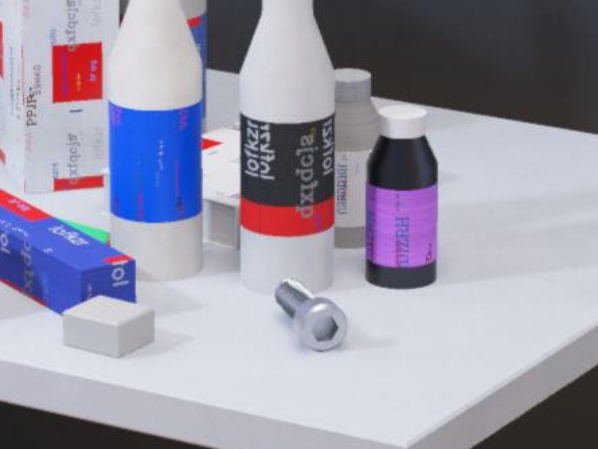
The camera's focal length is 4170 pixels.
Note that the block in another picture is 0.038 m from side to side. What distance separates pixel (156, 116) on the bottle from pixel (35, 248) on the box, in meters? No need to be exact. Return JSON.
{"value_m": 0.1}
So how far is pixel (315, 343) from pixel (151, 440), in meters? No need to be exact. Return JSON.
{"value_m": 0.8}
